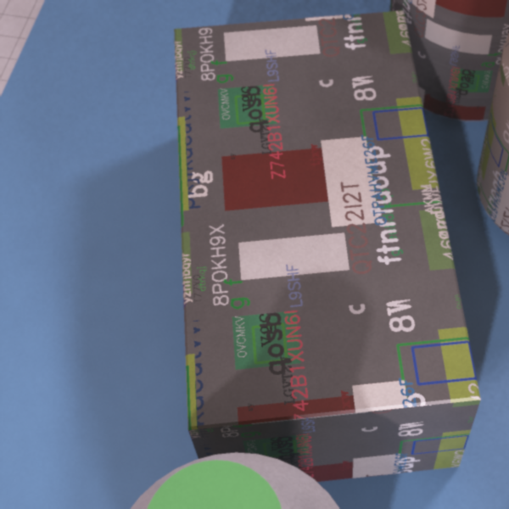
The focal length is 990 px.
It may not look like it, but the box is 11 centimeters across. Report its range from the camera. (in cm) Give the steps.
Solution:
Physical size = 11.0 cm (from the question)
Endpoints: (182, 260), (447, 239)
Apparent size = √((447 - 182)² + (260 - 239)²) = 266 px
Depth = focal length · physical size / apparent size = 990 · 11.0 / 266 = 40.9 cm
